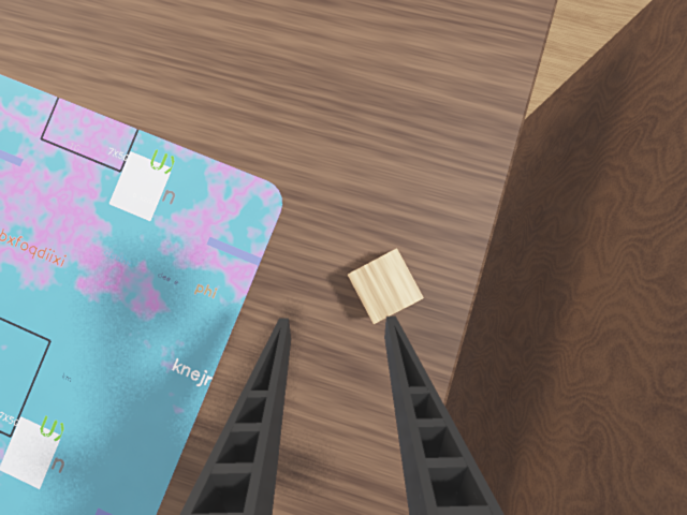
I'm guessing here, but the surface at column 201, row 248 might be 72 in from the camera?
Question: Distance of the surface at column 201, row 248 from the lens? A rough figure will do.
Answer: 8 in.

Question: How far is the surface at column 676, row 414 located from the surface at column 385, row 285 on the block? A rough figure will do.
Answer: 5 in.

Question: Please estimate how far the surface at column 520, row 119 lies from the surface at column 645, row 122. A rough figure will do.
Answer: 3 in.

